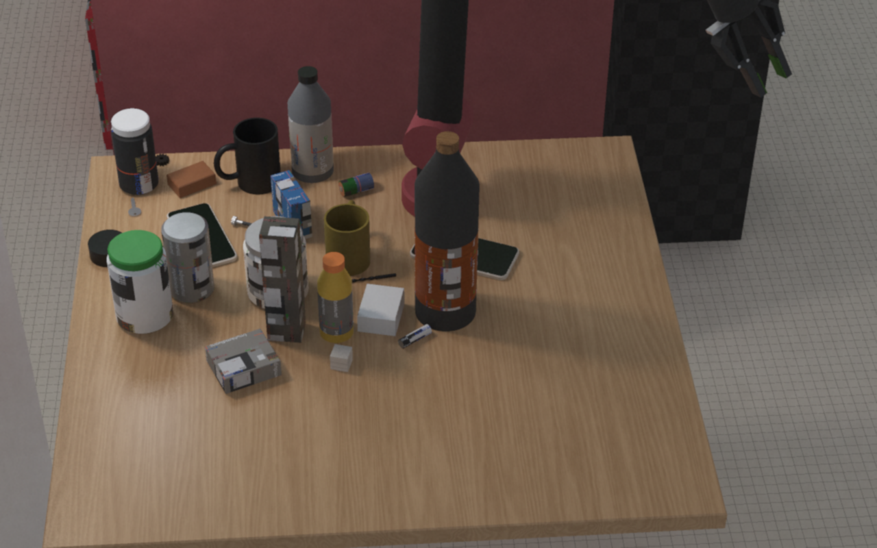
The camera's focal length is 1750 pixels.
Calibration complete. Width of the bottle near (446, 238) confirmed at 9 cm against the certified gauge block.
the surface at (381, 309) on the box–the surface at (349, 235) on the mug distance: 13 cm
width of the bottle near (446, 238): 9 cm
